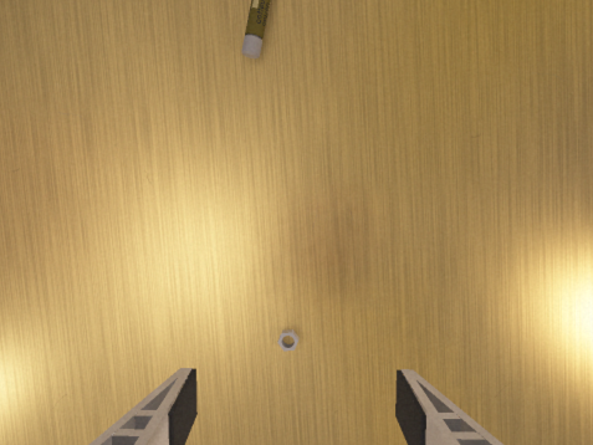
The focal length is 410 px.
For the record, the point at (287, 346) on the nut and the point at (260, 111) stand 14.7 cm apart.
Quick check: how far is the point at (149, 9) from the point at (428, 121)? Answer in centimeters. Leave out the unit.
18.2
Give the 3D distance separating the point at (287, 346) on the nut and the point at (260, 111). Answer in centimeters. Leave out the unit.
14.7
